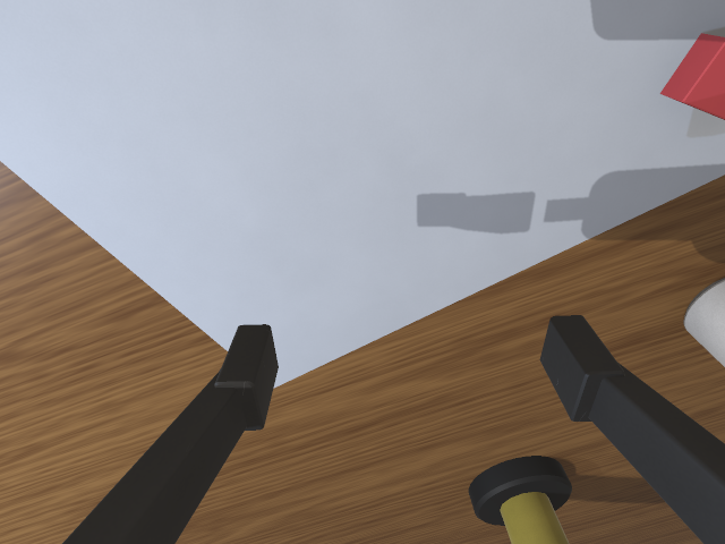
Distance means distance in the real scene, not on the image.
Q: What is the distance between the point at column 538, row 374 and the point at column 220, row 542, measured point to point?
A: Roughly 13.1 in
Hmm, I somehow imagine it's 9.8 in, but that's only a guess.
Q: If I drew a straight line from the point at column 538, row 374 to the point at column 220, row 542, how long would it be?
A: Roughly 13.1 in
